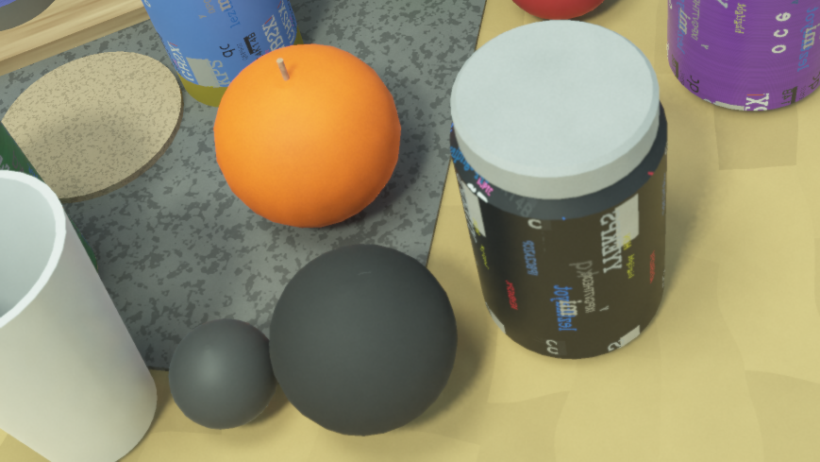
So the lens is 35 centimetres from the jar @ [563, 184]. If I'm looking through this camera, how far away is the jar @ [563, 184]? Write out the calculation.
Distance = 35.0 cm (as stated)
There's nothing to calculate: the depth is 35.0 cm.
